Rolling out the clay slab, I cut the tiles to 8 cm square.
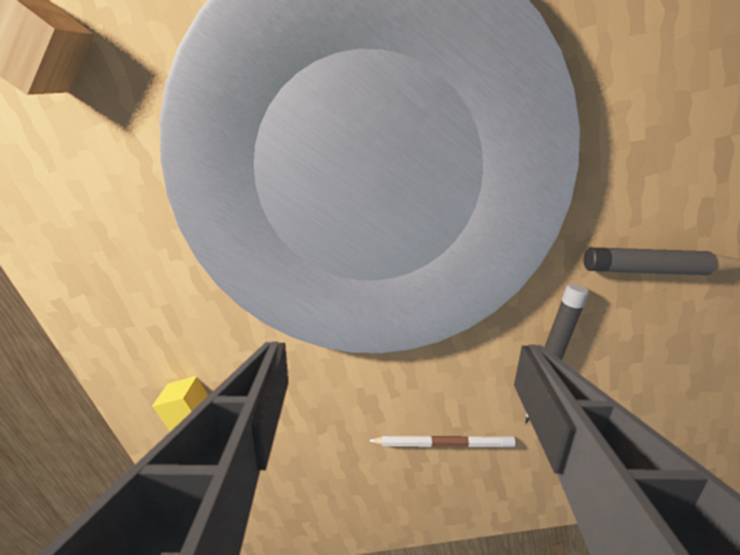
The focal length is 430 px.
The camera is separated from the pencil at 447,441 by 37 cm.
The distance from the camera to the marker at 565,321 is 31 cm.
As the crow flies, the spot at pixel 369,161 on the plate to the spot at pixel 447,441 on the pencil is 25 cm.
